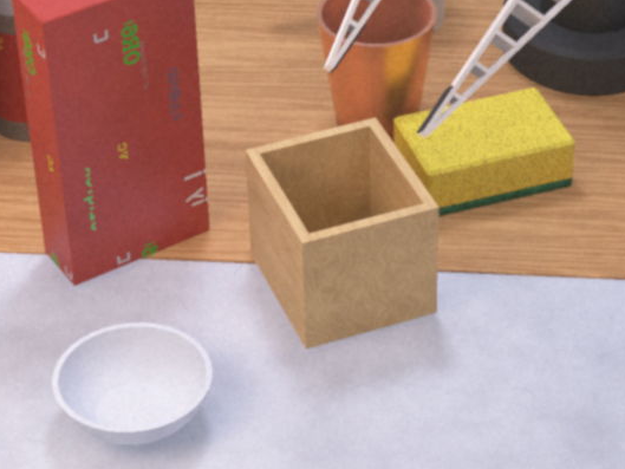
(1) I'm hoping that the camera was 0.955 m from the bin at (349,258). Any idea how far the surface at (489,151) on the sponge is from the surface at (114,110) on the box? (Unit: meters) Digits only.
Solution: 0.236
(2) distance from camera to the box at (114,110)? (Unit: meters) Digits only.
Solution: 1.186
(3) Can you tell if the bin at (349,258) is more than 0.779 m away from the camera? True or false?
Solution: true
